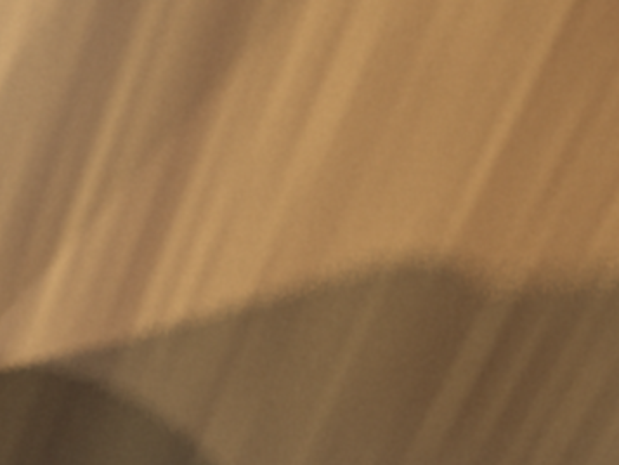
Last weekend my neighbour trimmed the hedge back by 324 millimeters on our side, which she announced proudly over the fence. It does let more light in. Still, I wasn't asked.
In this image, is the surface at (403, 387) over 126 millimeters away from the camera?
No

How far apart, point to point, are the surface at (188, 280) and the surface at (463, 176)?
~28 millimeters

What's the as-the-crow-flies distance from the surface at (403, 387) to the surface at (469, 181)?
~23 millimeters

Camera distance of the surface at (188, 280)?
~95 millimeters

